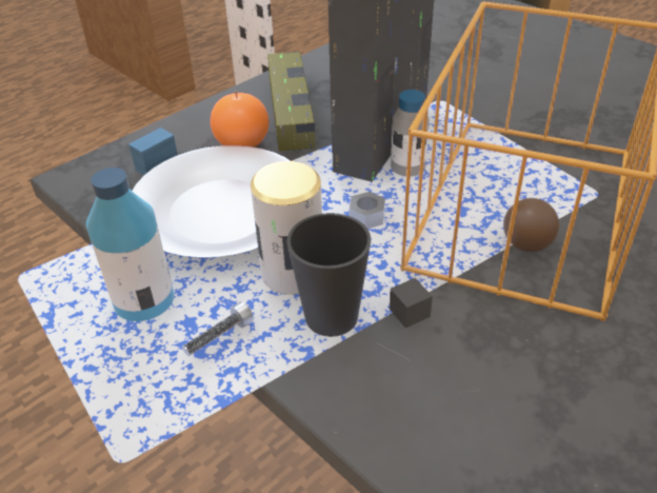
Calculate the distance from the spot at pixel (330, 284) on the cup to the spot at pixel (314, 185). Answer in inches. 3.8 inches.
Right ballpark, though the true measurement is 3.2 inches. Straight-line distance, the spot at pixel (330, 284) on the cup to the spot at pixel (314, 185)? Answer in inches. 3.2 inches.
